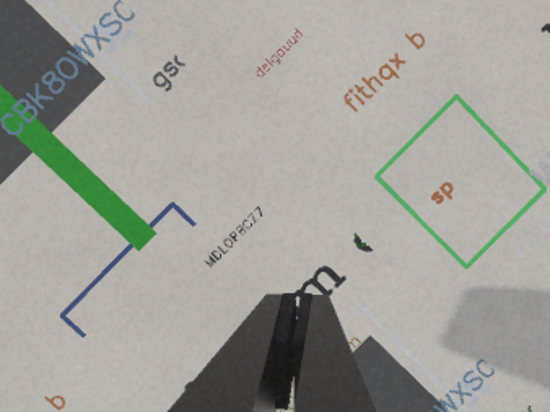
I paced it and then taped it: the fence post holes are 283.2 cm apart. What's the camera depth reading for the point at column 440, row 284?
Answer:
Somewhere near 16 cm.
